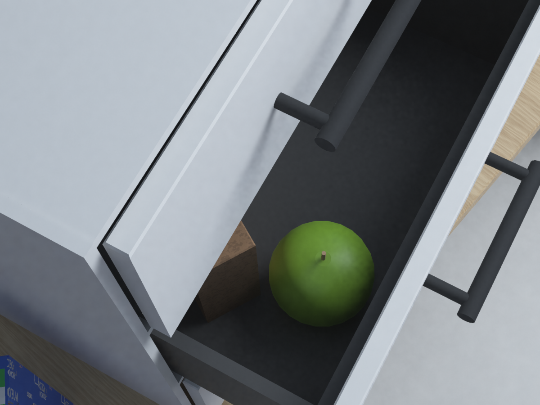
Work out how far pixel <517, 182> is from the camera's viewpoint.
65.8 inches.
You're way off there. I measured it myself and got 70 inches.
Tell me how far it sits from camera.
70 inches.
